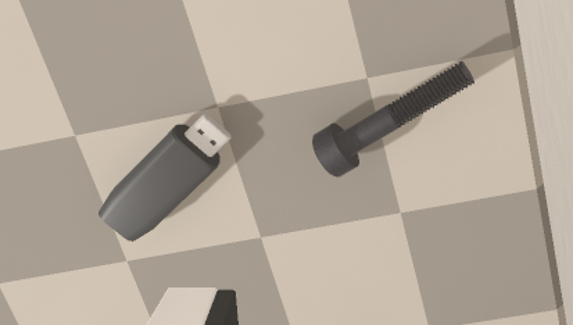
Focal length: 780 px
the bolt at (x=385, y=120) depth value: 169 millimetres
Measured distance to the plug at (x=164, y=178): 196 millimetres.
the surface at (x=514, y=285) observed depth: 204 millimetres
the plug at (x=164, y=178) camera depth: 196 millimetres
